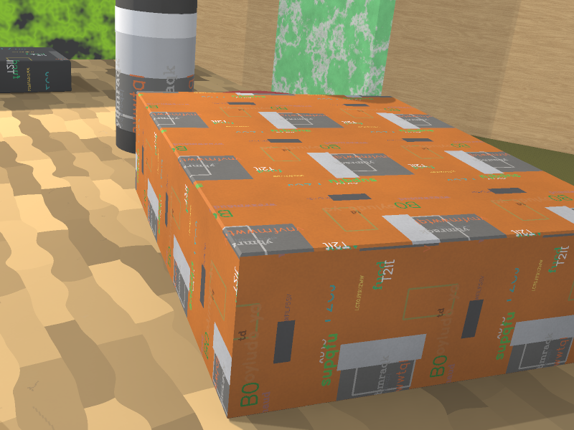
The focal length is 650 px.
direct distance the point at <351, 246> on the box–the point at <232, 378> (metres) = 0.06
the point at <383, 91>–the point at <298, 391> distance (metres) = 3.28
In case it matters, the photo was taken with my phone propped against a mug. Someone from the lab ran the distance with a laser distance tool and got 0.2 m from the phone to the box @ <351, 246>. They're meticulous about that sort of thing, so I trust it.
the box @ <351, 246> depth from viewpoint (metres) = 0.2
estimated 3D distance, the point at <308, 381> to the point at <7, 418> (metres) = 0.09
